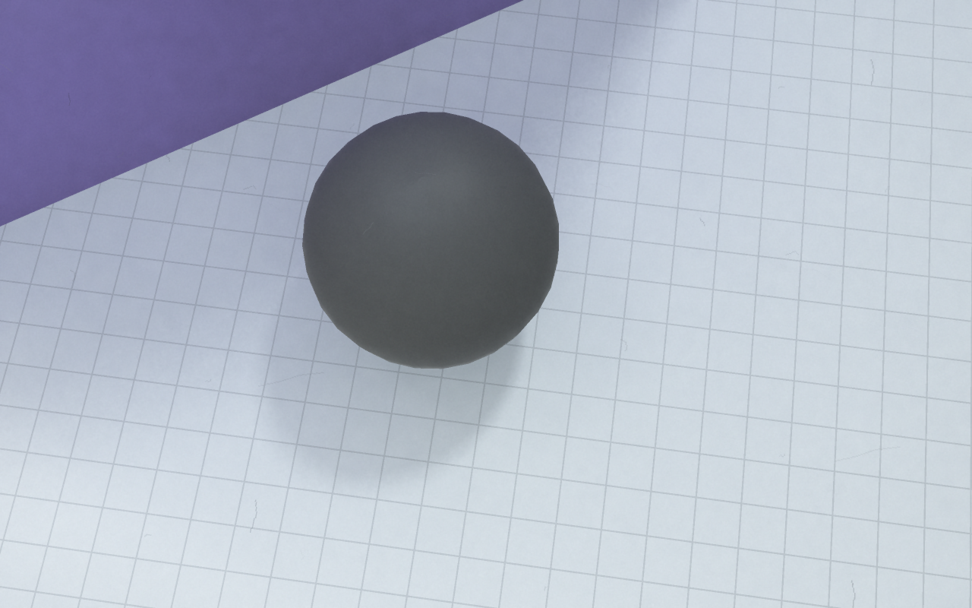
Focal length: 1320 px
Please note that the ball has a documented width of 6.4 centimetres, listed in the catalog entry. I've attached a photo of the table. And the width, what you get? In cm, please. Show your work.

True size ≈ 6.4 cm (from the question)
No estimate is needed, so the answer is 6.4 cm.
